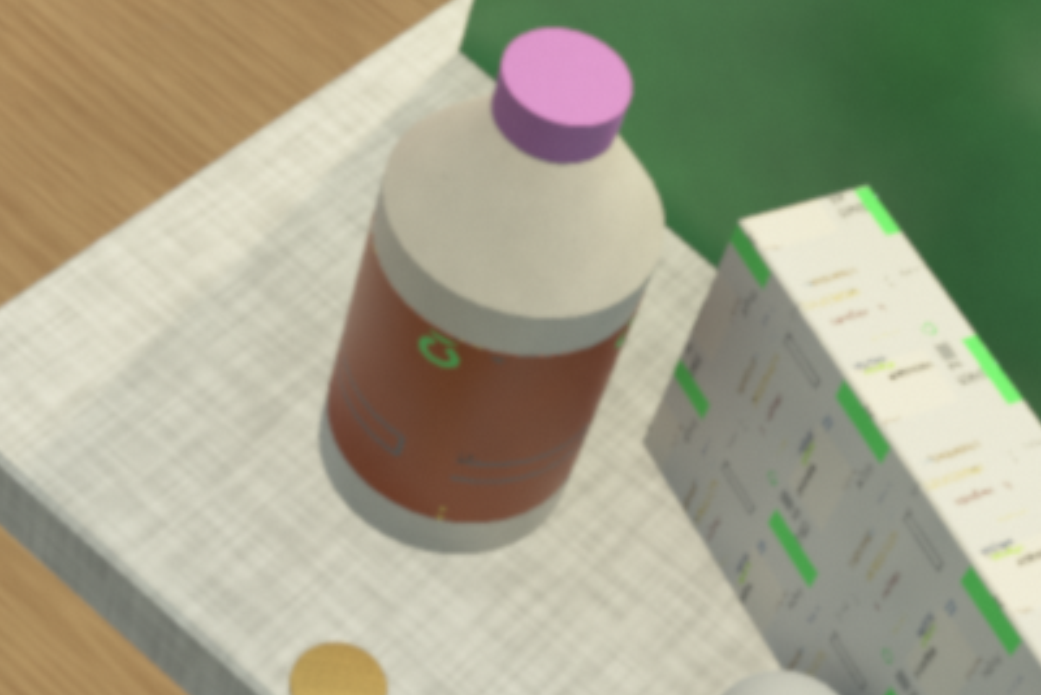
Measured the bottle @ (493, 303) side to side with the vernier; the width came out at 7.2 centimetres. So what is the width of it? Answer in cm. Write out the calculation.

Real size = 7.2 cm (as stated)
No estimate is needed, so the answer is 7.2 cm.
